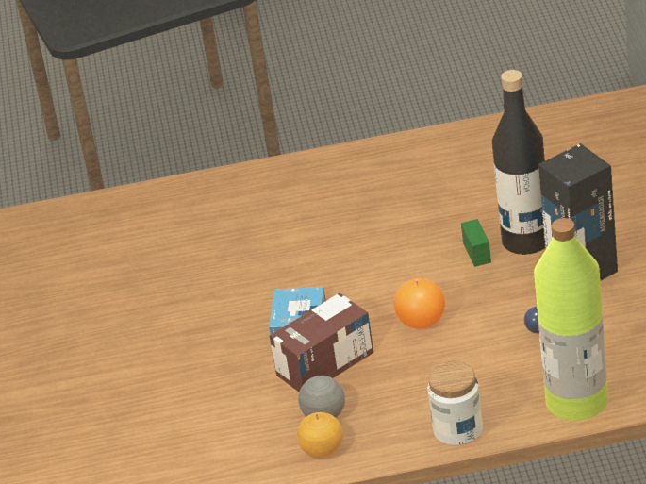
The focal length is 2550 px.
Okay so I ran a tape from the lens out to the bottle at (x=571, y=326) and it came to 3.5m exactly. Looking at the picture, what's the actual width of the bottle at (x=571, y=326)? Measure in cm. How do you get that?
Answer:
Depth = 350.0 cm (your figure)
Edges: (539, 321), (602, 317)
Size in the image = √((602 − 539)² + (321 − 317)²) = 63 px
Physical size = depth × size in the image / focal length = 350.0 × 63 / 2550 = 8.6 cm
